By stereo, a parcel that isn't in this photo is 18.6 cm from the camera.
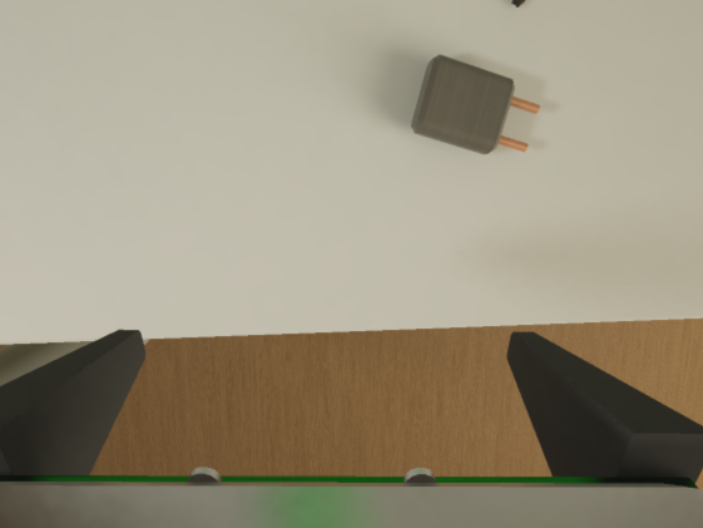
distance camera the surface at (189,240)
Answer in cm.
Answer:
20.5 cm
